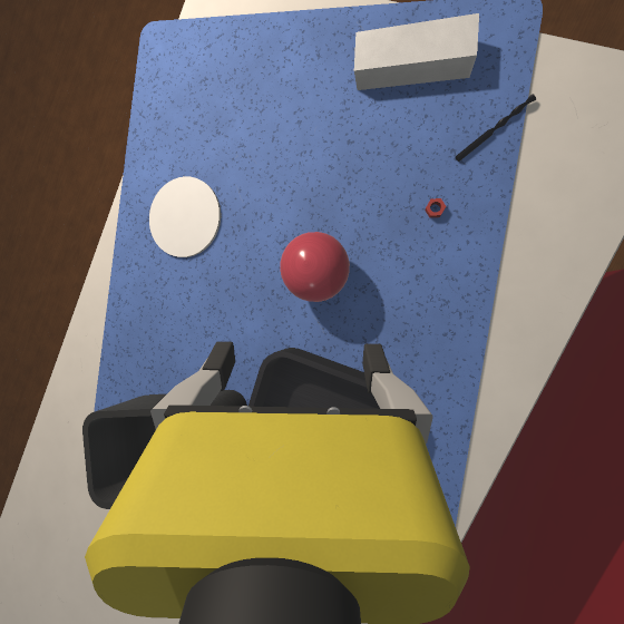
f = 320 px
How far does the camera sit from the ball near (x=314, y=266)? 0.28m
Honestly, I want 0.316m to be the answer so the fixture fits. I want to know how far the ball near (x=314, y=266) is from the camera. 0.28m
